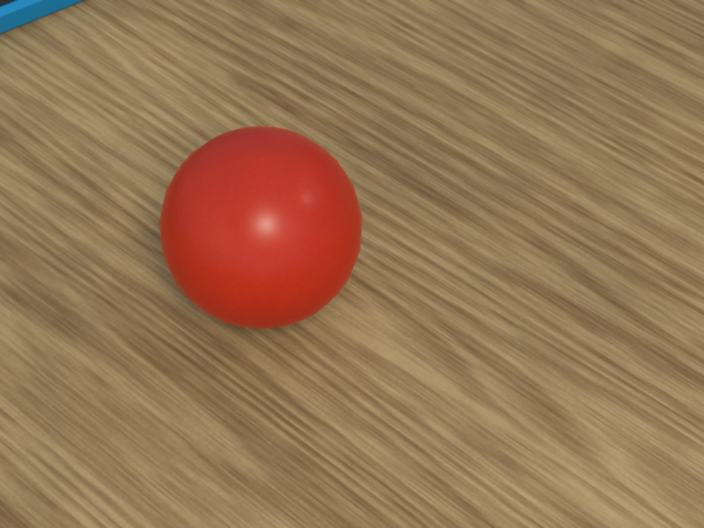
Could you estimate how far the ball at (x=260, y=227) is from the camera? 11 in
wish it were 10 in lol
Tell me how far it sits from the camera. 11 in
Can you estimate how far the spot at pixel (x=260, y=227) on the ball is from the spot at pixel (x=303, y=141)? 1 in
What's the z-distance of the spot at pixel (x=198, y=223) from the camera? 11 in
